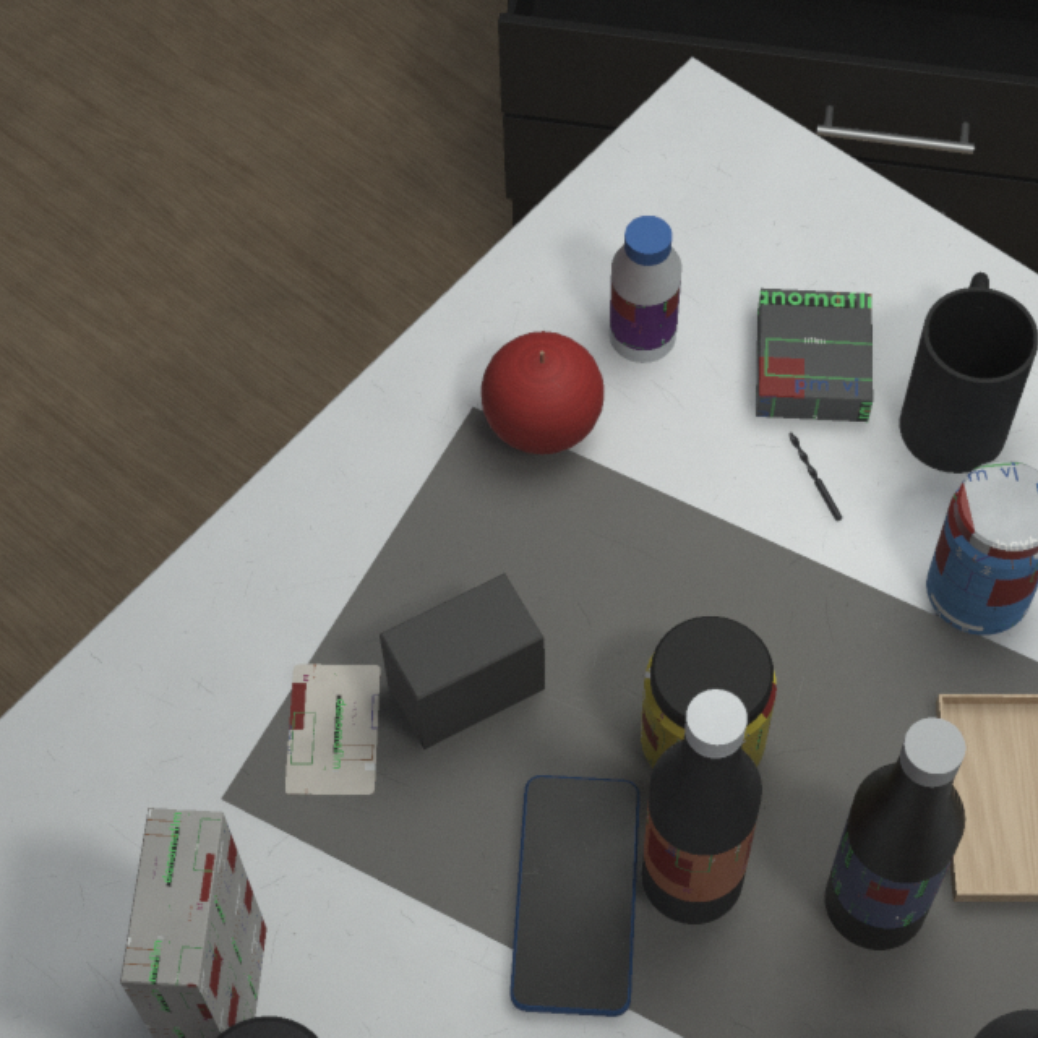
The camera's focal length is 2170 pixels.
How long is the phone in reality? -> about 0.141 meters
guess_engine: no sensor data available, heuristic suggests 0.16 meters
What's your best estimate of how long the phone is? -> about 0.141 meters
